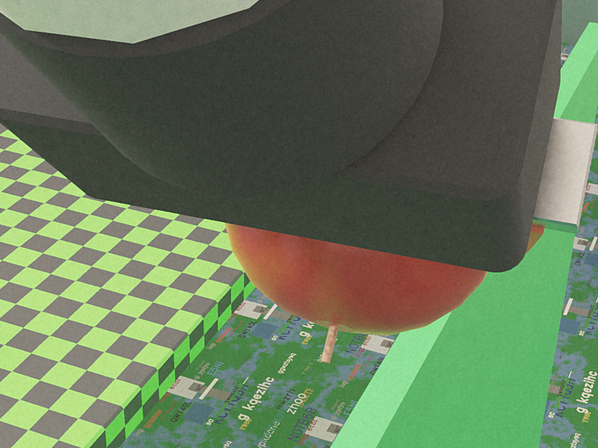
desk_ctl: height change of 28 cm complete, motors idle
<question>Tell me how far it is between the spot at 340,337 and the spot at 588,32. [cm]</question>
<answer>I get 102 centimetres.</answer>
